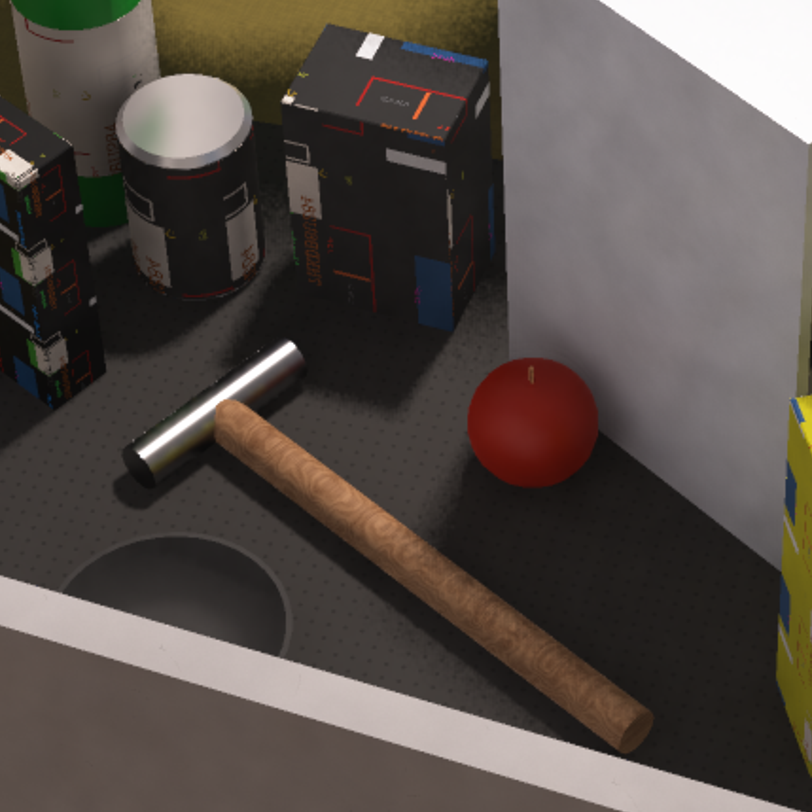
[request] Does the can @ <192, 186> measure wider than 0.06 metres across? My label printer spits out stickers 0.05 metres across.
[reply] yes
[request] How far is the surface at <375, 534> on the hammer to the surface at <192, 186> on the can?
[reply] They're about 0.22 metres apart.
